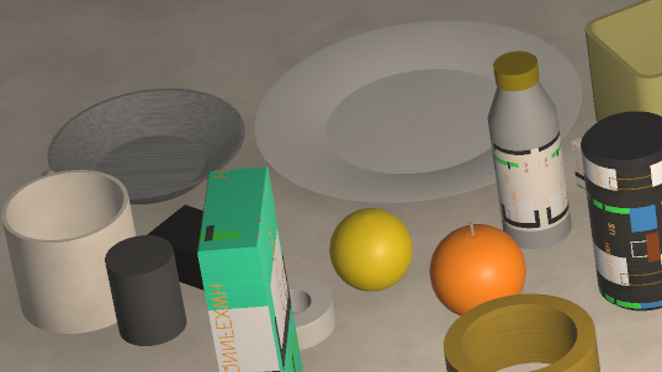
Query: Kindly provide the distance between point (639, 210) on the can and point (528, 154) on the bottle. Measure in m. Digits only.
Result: 0.12
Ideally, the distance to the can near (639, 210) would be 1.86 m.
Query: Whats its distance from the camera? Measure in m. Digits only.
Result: 2.98
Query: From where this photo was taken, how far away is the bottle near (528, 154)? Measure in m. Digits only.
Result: 3.07
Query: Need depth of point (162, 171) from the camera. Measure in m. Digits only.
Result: 3.25
